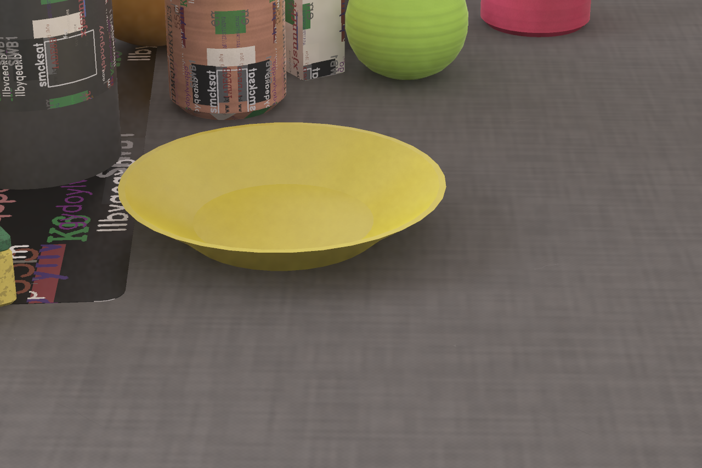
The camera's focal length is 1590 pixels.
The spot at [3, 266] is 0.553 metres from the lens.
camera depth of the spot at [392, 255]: 0.598 metres
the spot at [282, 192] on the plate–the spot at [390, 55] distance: 0.134 metres
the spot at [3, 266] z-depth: 0.553 metres
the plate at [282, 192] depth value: 0.643 metres
